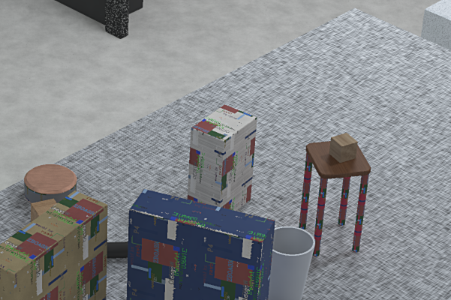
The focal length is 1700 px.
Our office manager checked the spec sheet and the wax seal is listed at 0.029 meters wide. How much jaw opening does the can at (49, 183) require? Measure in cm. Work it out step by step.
Depth ≈ 272.0 cm
Edge pixels: (24, 183), (76, 183)
Apparent size = 76 - 24 = 52 px
True size = depth · apparent size / focal length = 272.0 · 52 / 1700 = 8.3 cm
